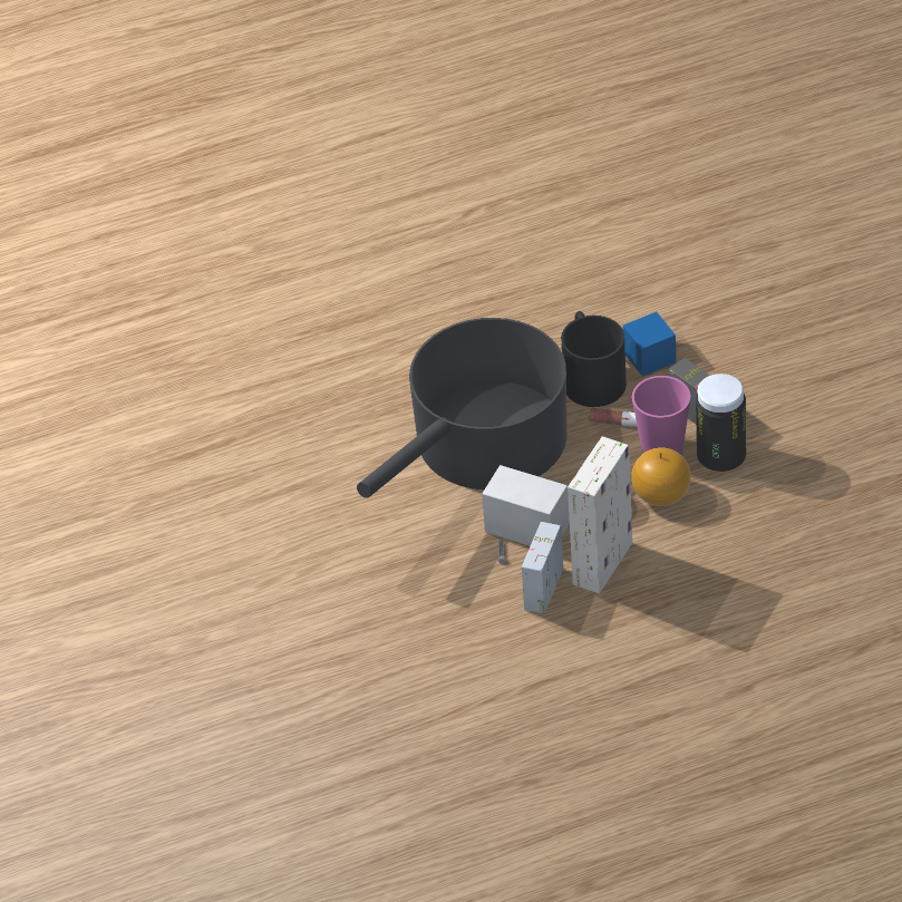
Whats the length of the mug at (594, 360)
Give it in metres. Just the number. 0.12
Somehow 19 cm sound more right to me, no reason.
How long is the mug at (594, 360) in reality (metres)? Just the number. 0.12
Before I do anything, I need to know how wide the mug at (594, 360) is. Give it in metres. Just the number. 0.08
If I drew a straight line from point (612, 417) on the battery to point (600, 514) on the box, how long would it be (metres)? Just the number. 0.3
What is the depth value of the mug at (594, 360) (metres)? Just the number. 4.98
